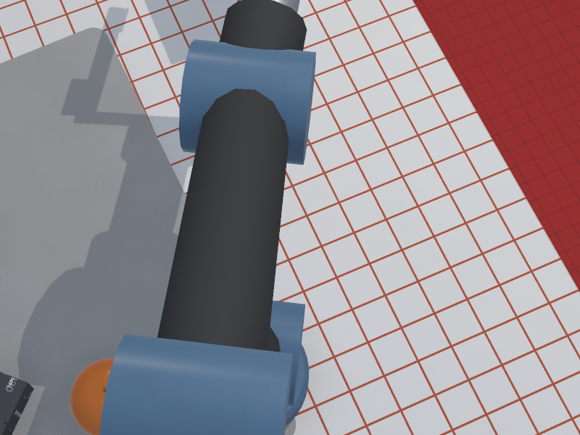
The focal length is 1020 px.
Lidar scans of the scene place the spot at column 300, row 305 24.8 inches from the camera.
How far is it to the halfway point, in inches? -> 12.4 inches
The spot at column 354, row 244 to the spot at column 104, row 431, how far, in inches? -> 15.4 inches
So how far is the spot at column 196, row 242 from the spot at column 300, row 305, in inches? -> 6.9 inches
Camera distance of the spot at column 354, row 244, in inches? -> 29.8 inches
